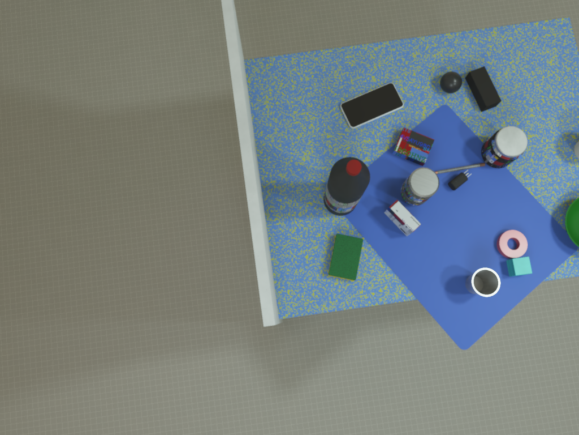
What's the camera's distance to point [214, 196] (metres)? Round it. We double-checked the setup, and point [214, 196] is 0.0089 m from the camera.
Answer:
It looks closer to 2.4 m, so I'd double-check that 0.0089 m.
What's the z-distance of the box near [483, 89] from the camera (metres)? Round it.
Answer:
1.5 m from the camera.
